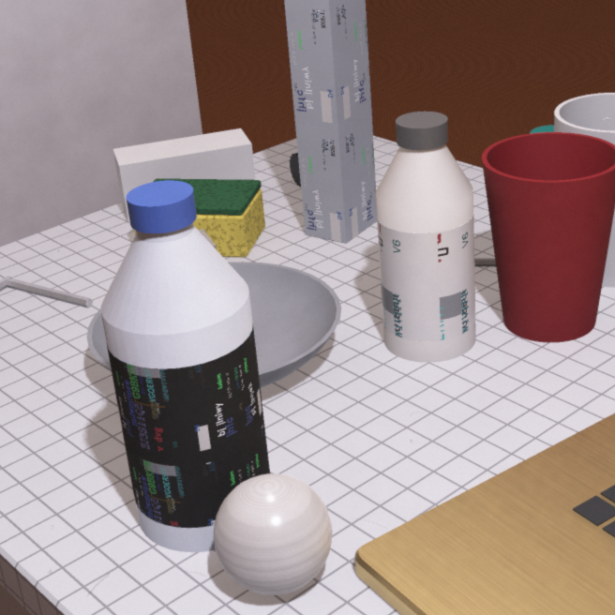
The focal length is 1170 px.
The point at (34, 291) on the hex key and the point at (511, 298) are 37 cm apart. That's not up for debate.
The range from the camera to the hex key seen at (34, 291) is 91 cm.
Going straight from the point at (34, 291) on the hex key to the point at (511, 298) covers 37 cm.
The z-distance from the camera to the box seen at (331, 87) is 89 cm.
